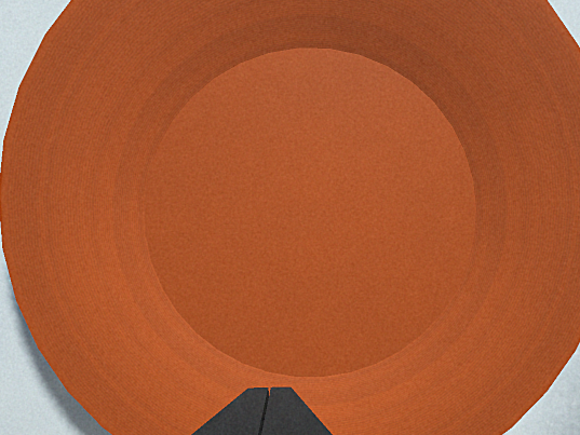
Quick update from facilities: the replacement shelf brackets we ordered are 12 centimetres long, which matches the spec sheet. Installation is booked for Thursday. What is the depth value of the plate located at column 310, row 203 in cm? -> 20.5 centimetres
